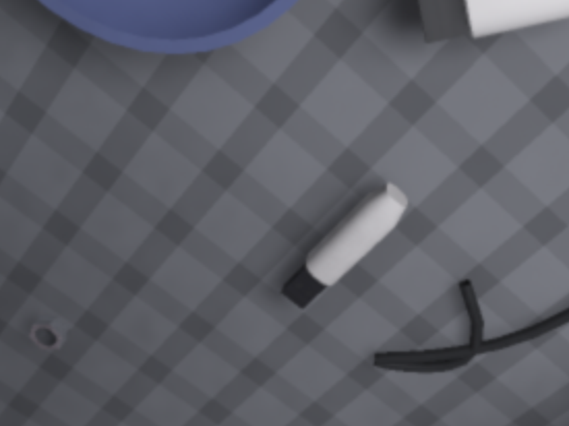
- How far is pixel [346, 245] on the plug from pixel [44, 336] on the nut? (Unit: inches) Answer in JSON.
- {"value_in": 4.3}
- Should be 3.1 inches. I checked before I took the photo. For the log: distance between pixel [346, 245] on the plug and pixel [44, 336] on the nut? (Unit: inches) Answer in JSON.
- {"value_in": 3.1}
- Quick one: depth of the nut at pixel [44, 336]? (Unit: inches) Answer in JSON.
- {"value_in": 6.5}
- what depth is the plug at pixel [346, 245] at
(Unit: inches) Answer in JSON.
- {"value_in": 5.1}
